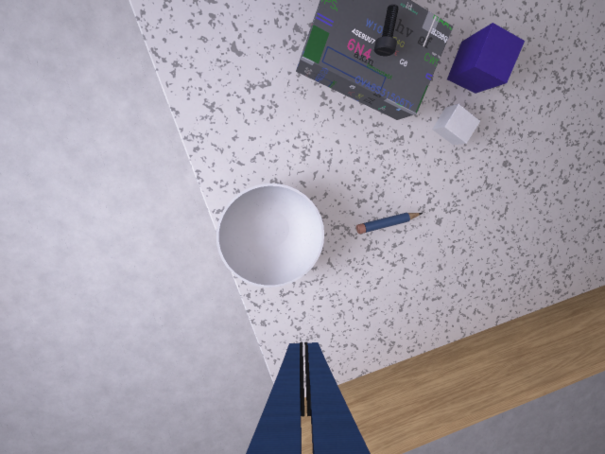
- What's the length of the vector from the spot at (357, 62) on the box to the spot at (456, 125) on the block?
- ~6.4 inches
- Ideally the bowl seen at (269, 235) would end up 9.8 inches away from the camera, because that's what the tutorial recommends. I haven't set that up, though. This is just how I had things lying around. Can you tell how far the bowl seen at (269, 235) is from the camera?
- ~14.8 inches
